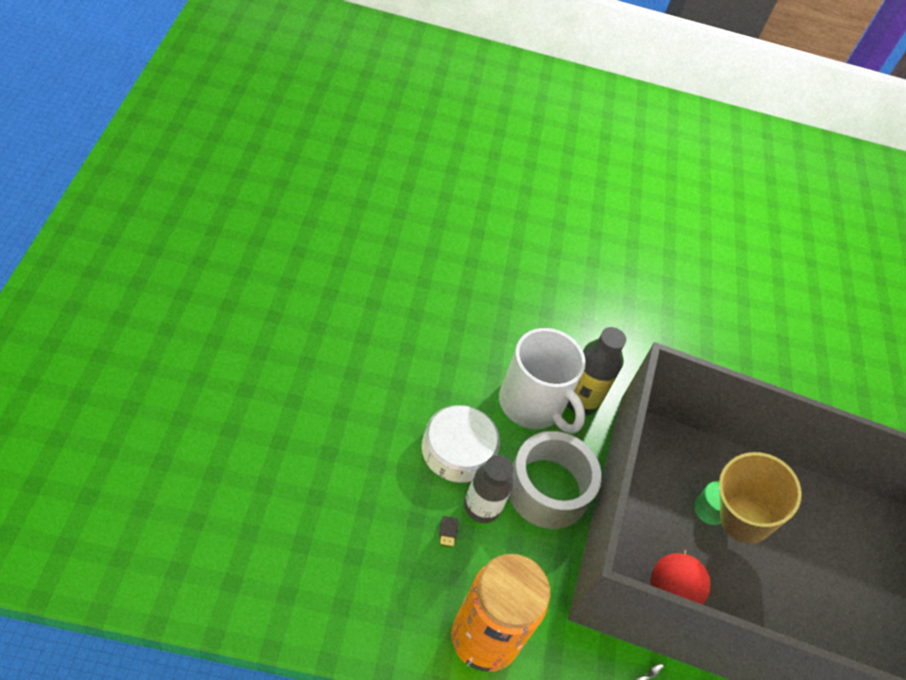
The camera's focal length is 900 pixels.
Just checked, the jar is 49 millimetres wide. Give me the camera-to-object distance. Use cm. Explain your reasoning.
Actual size = 4.9 cm (from the question)
Opposite edges: (466, 596), (535, 630)
Size in the image = sqrt((535 - 466)^2 + (630 - 596)^2) = 77 px
Depth = focal length * actual size / size in the image = 900 * 4.9 / 77 = 57.3 cm
